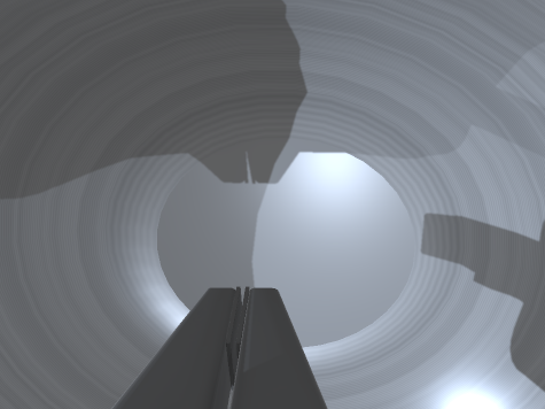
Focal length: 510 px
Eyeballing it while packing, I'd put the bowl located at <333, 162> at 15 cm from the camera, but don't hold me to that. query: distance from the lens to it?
12.5 cm
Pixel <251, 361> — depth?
8.3 cm
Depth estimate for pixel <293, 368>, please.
8.1 cm
